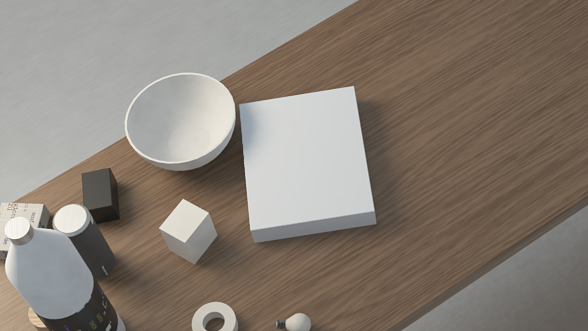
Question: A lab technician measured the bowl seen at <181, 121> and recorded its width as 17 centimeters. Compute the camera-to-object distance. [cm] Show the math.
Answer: True span = 17.0 cm (from the question)
Edge pixels: (125, 121), (234, 121)
Span in pixels = 234 - 125 = 109 px
Focal length ~ 1040 px
Depth = focal length * true span / span in pixels = 1040 * 17.0 / 109 = 162.2 cm
